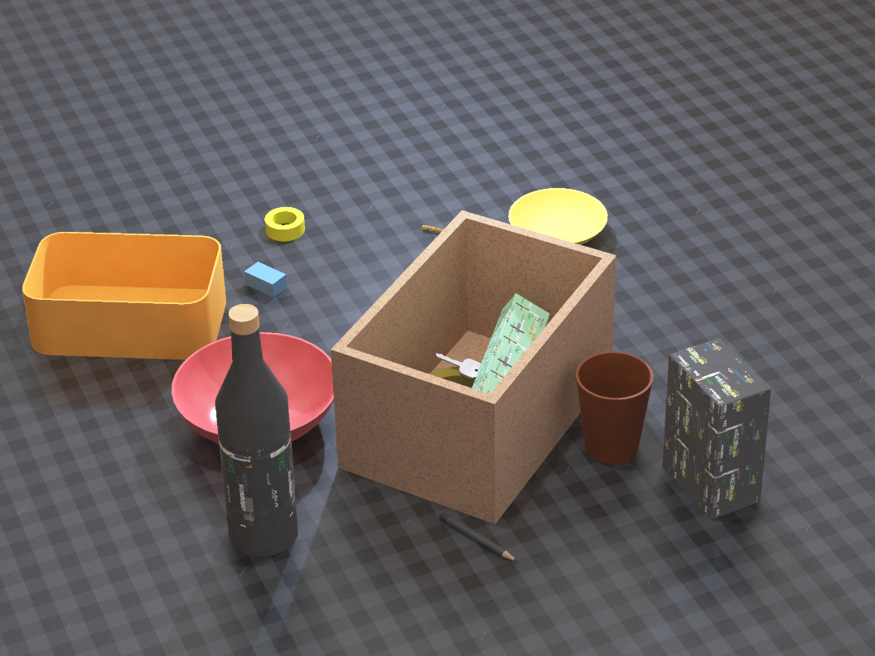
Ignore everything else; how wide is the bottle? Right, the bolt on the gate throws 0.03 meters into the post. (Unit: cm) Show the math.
Depth ≈ 221.0 cm
Edge pixels: (218, 433), (289, 427)
Span in the image = √((289 − 218)² + (433 − 427)²) = 71 px
Focal length ≈ 2130 px
Real span = depth × span in the image ÷ focal length = 221.0 × 71 ÷ 2130 = 7.4 cm
